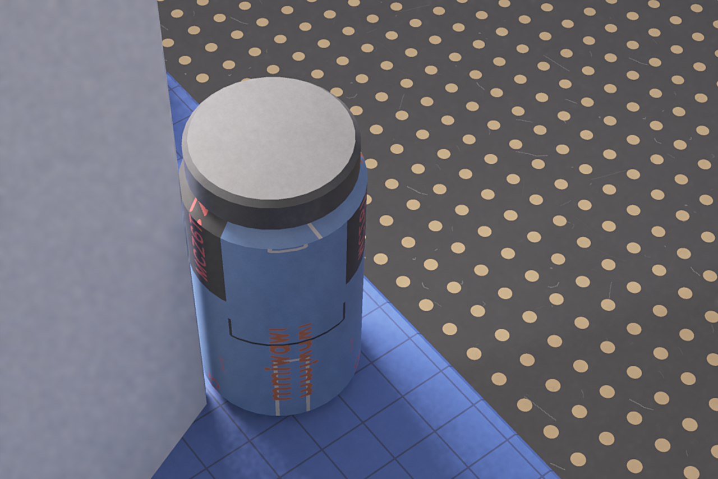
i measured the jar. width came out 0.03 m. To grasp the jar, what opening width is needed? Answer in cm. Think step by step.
True size ~ 3.0 cm (from the question)
No estimate is needed, so the answer is 3.0 cm.
